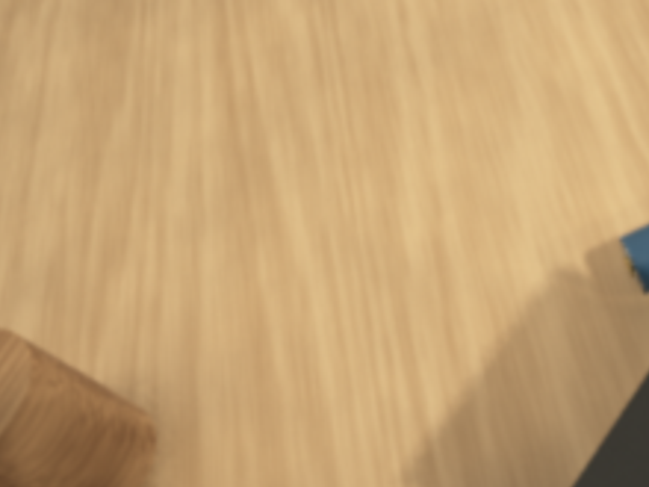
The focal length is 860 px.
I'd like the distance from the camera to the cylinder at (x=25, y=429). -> Seen from the camera, the cylinder at (x=25, y=429) lies at a depth of 28 cm.
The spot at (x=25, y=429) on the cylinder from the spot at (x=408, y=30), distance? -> In the real scene, the spot at (x=25, y=429) on the cylinder and the spot at (x=408, y=30) are separated by 23 cm, point to point.
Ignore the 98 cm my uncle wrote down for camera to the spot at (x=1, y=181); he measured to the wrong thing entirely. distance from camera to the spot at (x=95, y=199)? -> The depth of the spot at (x=95, y=199) is 42 cm.
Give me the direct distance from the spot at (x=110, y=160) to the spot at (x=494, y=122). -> From the spot at (x=110, y=160) to the spot at (x=494, y=122) it is 19 cm.
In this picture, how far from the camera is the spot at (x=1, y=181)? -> In camera coordinates, the spot at (x=1, y=181) has a depth of 46 cm.
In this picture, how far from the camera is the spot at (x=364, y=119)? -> Relative to the camera, the spot at (x=364, y=119) sits at a depth of 38 cm.
